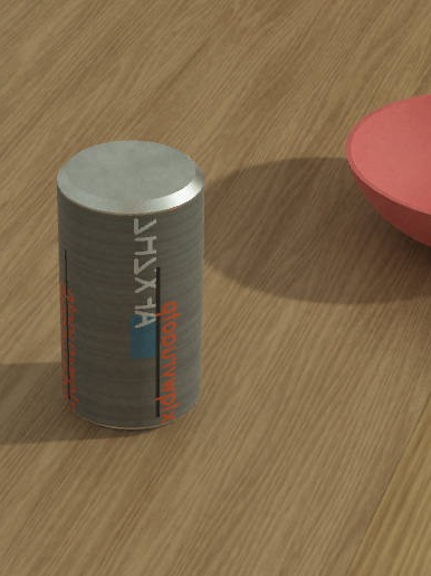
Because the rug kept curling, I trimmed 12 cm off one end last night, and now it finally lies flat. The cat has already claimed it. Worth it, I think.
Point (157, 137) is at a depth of 119.1 cm.
